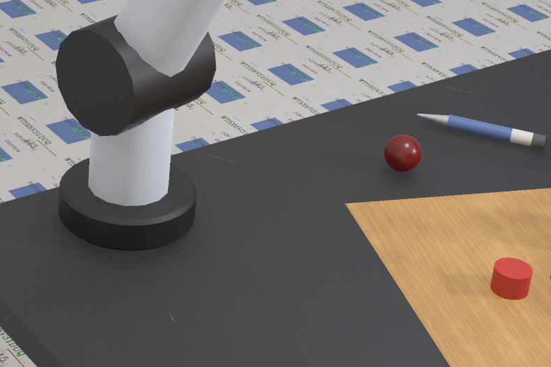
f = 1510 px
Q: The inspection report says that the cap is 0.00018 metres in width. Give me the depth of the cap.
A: 1.39 metres
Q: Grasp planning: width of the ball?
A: 0.04 metres
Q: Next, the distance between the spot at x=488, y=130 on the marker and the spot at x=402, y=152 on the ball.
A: 0.15 metres
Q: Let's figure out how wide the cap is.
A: Roughly 0.04 metres. The 0.00018 metres figure must have the wrong number or unit.
